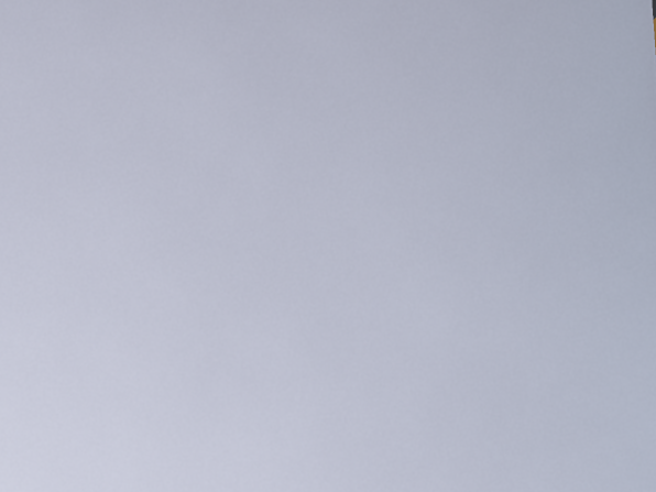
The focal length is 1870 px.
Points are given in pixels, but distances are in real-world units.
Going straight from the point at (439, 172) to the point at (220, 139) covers 0.05 meters.
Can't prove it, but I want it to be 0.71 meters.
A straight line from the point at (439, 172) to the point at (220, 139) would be 0.05 meters long.
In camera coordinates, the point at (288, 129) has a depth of 0.4 meters.
